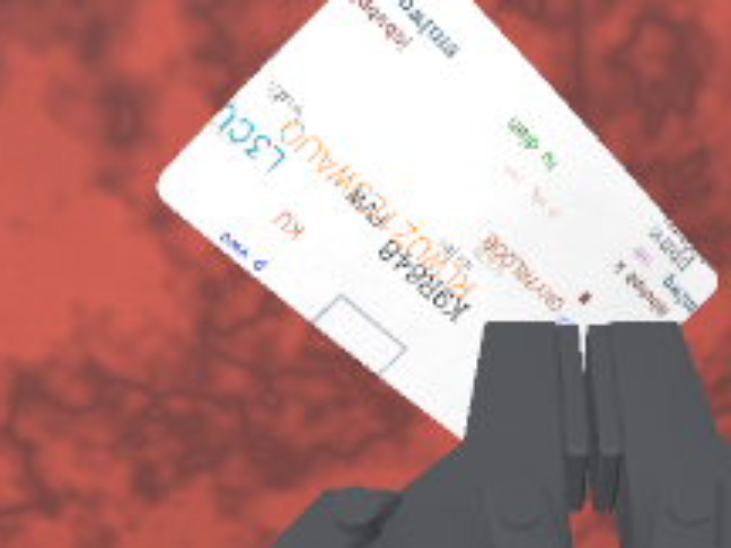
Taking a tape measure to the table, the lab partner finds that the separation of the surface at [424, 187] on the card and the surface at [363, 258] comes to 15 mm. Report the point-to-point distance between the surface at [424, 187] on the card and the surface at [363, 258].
15 mm
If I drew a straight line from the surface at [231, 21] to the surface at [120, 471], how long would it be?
80 mm
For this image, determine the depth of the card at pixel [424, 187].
148 mm
